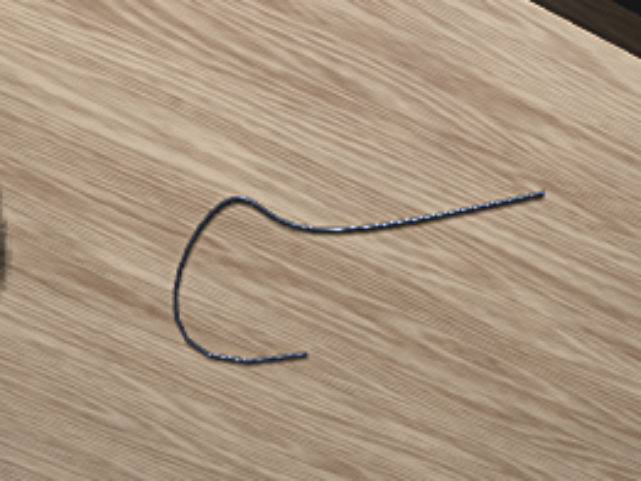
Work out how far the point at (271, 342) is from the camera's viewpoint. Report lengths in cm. 44.7 cm
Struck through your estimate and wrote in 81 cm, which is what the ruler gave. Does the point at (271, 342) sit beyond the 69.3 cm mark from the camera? yes
